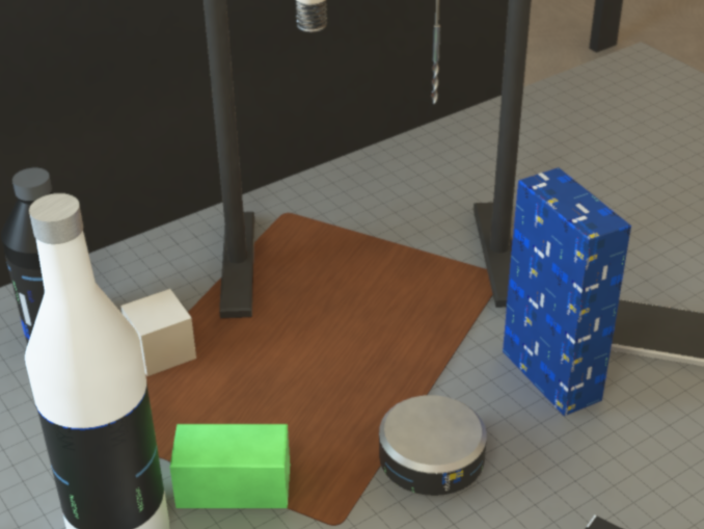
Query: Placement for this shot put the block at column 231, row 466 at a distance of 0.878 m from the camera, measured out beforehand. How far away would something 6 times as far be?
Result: 5.268 m
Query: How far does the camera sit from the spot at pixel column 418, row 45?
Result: roughly 1.631 m
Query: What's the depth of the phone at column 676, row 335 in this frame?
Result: roughly 1.055 m
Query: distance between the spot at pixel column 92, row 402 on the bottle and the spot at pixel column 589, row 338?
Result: roughly 0.404 m
